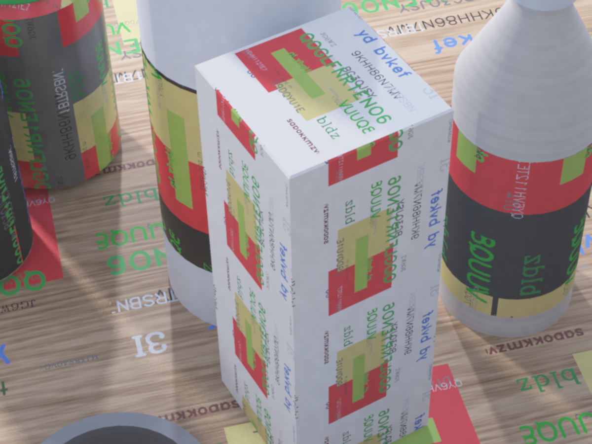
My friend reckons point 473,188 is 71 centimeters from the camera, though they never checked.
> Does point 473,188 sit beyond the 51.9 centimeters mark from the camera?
yes
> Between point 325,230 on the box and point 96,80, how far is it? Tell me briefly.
Roughly 25.1 centimeters in a straight line.
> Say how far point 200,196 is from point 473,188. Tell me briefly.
12.3 centimeters or so.
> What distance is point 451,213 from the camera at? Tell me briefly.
Roughly 68.3 centimeters from the viewpoint.
